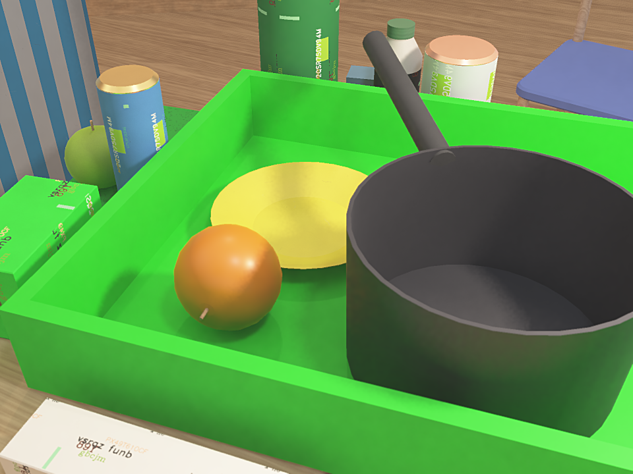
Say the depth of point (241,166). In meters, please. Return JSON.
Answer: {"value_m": 0.717}
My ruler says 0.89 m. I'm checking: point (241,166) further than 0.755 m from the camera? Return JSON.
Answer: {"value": true}
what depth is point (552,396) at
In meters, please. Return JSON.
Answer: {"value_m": 0.48}
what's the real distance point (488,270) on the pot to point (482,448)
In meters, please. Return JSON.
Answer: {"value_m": 0.278}
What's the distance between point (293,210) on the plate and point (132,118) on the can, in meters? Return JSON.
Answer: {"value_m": 0.208}
